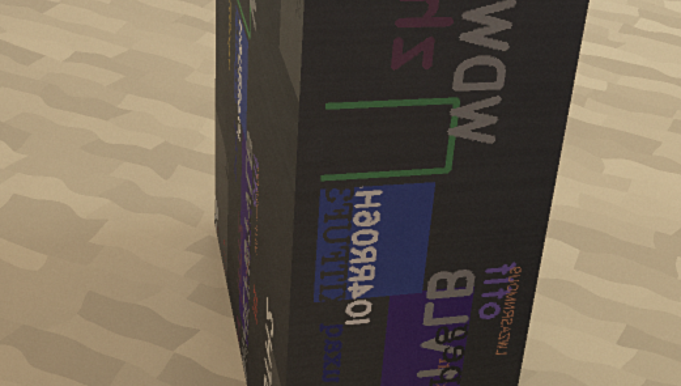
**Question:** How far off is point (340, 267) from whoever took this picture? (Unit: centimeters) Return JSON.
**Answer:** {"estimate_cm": 26.8}

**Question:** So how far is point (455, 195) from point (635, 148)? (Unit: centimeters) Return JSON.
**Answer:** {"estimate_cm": 27.5}

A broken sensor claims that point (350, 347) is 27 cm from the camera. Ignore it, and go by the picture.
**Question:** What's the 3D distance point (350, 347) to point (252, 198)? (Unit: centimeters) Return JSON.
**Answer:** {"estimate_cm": 6.3}

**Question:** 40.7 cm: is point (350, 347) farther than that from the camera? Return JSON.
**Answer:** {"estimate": false}

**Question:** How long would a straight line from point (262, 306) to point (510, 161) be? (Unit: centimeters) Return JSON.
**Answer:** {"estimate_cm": 9.4}

